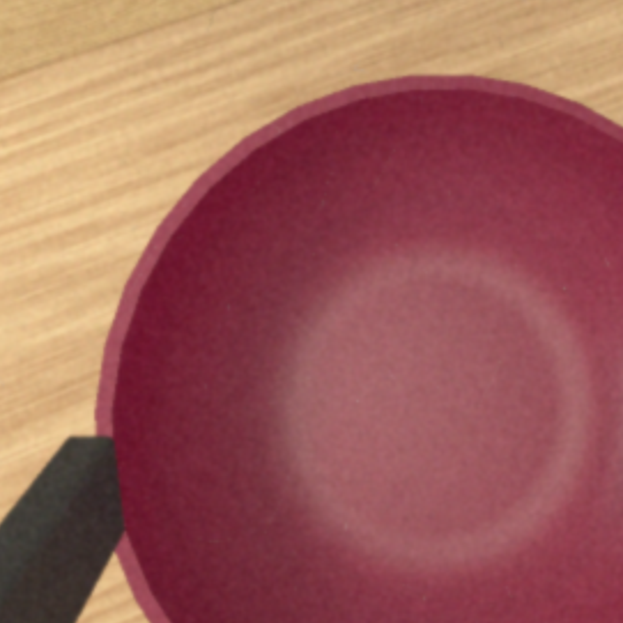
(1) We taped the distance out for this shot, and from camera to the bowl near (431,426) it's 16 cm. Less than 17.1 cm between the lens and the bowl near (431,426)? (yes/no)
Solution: yes
